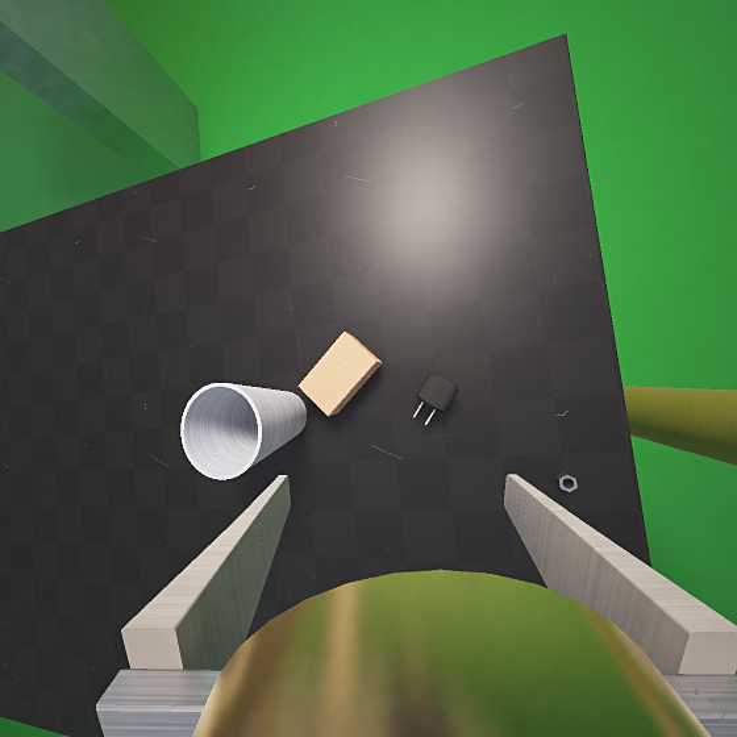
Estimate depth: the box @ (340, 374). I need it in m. It's about 0.26 m away.
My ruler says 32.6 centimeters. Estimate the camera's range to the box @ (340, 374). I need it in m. The depth is 0.326 m.
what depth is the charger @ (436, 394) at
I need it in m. The camera is 0.304 m from the charger @ (436, 394).
